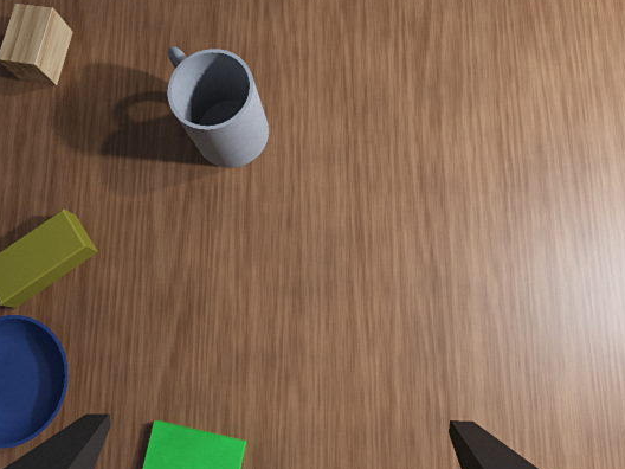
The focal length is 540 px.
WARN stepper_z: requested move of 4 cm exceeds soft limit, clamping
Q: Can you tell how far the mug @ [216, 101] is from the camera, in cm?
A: 50.6 centimeters
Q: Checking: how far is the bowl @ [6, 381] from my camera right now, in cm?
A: 45.9 centimeters
